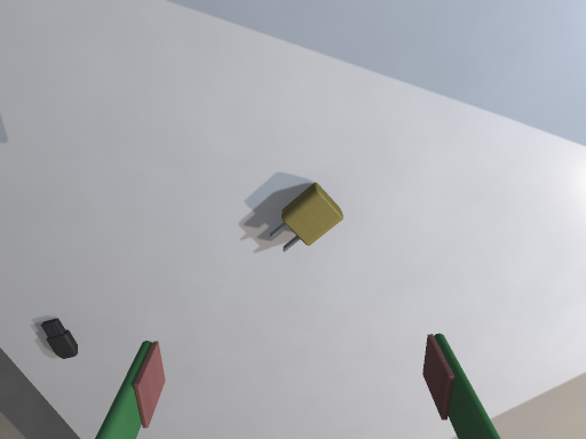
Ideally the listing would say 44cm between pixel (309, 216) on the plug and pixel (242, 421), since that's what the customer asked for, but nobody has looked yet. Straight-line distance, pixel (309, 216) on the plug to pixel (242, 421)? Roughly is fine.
approx. 20cm
